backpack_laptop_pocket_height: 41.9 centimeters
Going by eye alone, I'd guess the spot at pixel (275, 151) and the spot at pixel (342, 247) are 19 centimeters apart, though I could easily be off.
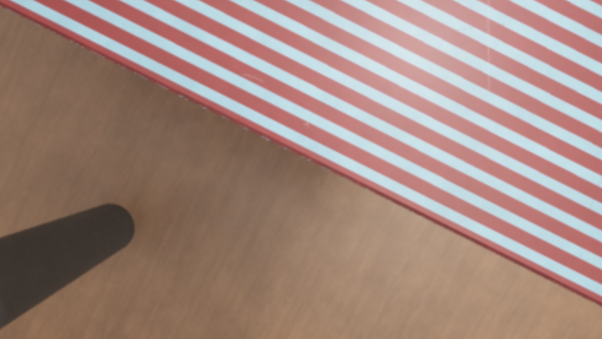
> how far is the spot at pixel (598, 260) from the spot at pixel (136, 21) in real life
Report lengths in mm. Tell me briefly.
About 308 millimeters apart.
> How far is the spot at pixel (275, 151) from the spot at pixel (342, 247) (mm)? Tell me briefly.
I'd say 215 millimeters.
